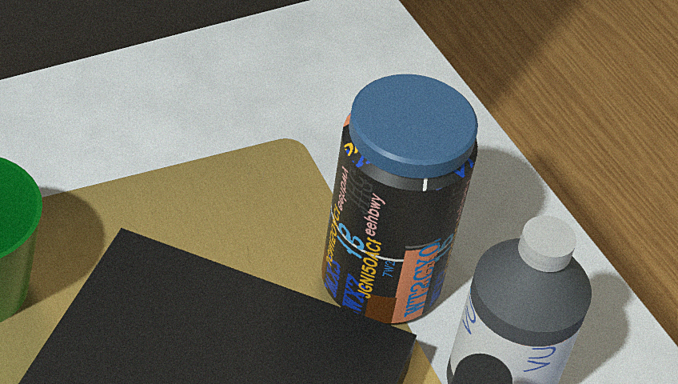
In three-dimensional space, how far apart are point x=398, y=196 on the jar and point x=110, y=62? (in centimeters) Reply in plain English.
The segment joining point x=398, y=196 on the jar and point x=110, y=62 has a length of 32.6 cm.
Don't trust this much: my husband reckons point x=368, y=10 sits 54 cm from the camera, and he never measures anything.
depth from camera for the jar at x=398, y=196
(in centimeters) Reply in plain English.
Measured from the camera, the jar at x=398, y=196 is 75 cm away.
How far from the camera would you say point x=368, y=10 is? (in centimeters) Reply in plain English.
The camera sees point x=368, y=10 at a depth of 105.5 cm.
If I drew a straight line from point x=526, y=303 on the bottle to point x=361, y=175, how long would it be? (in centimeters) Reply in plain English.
From point x=526, y=303 on the bottle to point x=361, y=175 it is 11.8 cm.
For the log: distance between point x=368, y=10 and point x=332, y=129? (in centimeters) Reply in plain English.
Between point x=368, y=10 and point x=332, y=129, the distance is 14 cm.
